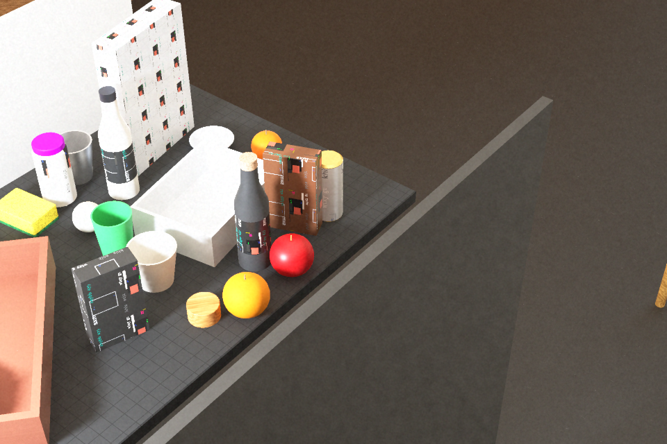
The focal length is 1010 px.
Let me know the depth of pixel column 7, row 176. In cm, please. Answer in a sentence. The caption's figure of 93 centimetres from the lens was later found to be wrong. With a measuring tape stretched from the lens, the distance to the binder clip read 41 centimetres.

I'd estimate 218 centimetres.

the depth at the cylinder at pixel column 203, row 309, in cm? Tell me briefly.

Estimated at 168 centimetres.

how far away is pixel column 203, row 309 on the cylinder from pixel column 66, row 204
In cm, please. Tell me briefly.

About 42 centimetres.

